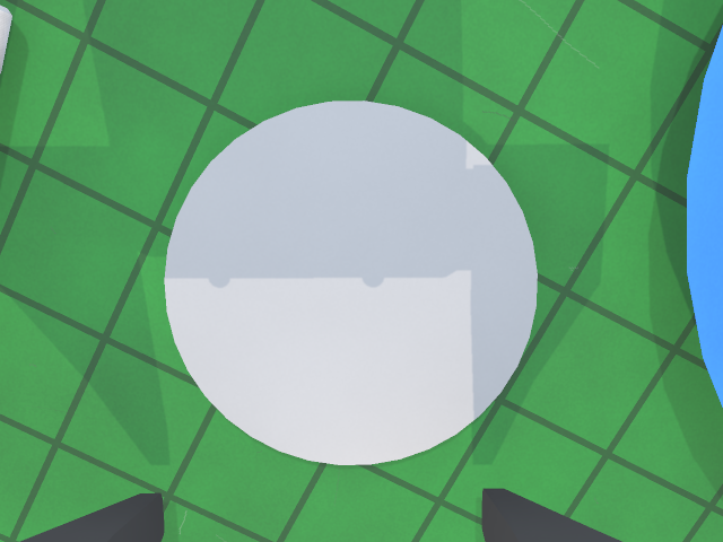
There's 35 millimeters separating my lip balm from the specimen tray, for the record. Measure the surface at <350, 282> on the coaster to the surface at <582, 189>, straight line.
Approximately 58 millimeters

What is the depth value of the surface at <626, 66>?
Approximately 131 millimeters

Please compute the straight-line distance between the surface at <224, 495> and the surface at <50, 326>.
Approximately 61 millimeters

